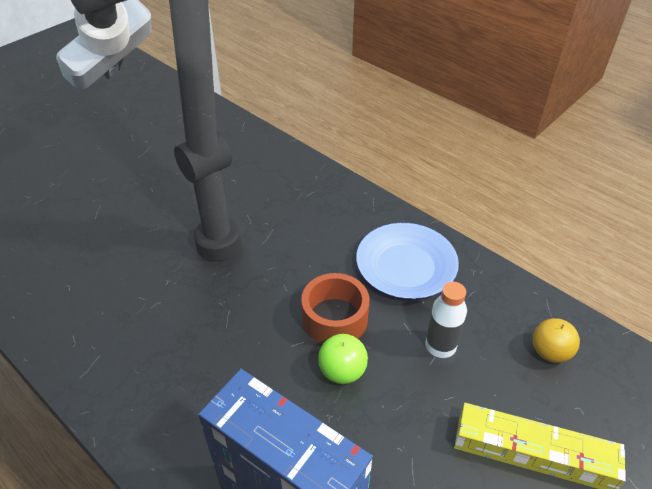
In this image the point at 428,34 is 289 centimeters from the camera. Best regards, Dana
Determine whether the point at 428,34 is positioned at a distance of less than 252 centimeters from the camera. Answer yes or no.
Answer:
no
